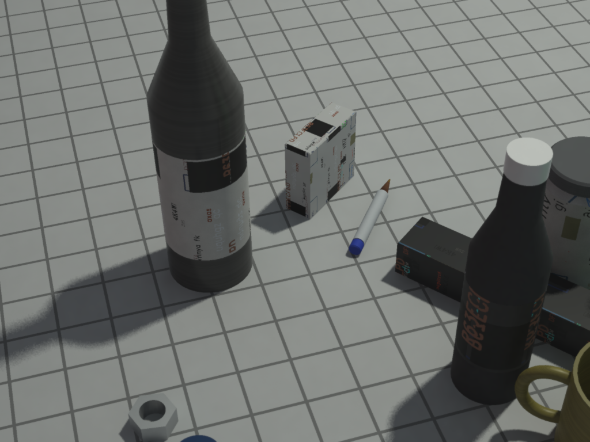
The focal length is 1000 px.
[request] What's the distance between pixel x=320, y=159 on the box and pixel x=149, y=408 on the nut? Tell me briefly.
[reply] About 0.282 m apart.
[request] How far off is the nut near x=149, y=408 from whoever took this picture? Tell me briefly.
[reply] Looks like 0.78 m.
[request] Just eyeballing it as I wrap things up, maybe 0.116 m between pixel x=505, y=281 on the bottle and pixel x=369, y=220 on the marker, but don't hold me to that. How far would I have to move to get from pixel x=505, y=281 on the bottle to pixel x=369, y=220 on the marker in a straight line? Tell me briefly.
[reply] It's about 0.253 m.
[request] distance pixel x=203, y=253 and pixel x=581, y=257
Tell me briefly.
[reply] Around 0.317 m, point to point.
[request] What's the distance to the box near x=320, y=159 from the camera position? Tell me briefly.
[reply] Approximately 0.92 m.
